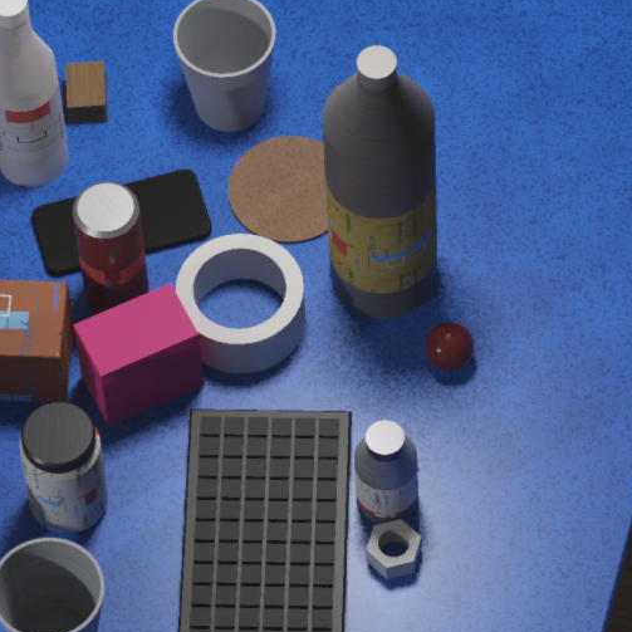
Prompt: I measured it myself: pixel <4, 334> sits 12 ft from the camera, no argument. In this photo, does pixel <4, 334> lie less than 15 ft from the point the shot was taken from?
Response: Yes.

